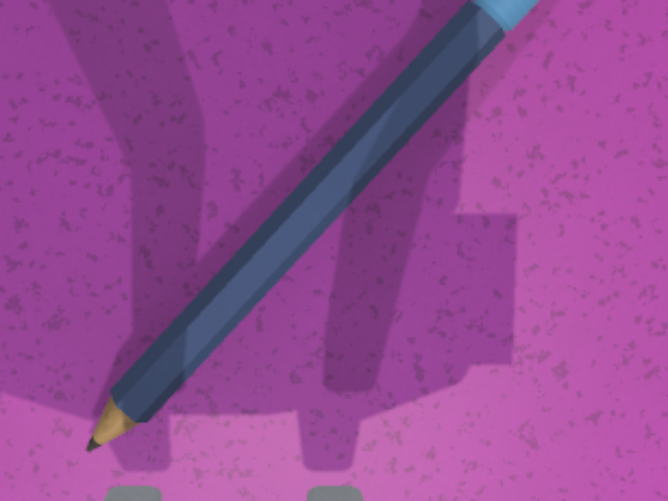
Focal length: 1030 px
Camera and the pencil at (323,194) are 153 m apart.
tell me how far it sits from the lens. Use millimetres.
About 153 mm, going by the photo. Is 153 m a typo?
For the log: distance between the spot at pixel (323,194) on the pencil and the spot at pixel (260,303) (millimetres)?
Somewhere around 22 mm.
